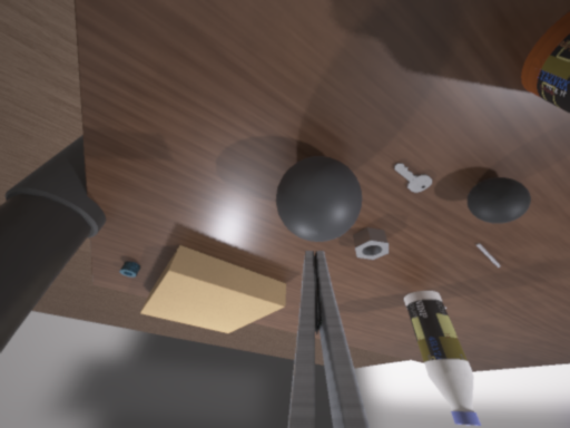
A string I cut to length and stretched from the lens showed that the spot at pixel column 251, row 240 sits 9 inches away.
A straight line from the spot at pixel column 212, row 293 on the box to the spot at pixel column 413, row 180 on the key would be 9 inches long.
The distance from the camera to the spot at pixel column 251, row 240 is 9 inches.
